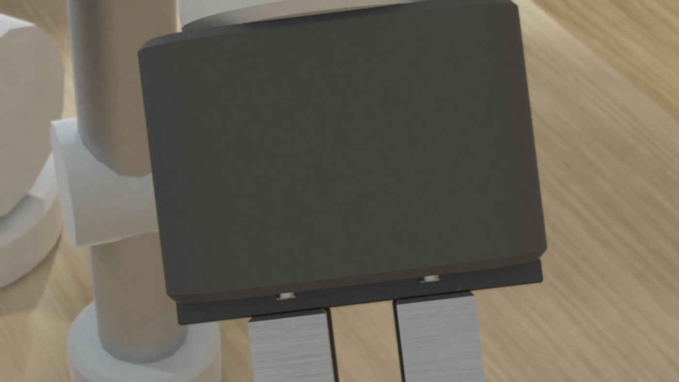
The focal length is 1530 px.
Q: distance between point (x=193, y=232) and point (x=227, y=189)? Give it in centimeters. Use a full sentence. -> Measured in 3D, the distance from point (x=193, y=232) to point (x=227, y=189) is 1.3 cm.
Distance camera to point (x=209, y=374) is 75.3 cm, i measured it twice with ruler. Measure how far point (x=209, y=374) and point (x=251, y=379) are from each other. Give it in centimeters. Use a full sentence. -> Taking depth into account, point (x=209, y=374) and point (x=251, y=379) are 3.7 cm apart.
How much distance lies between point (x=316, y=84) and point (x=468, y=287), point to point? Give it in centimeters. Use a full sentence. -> A straight line from point (x=316, y=84) to point (x=468, y=287) would be 6.4 cm long.
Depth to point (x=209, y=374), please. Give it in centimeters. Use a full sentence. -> The scene depth at point (x=209, y=374) is 75.3 cm.
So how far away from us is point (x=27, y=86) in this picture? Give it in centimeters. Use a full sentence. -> Along the camera's viewing axis, point (x=27, y=86) is 79.9 cm out.
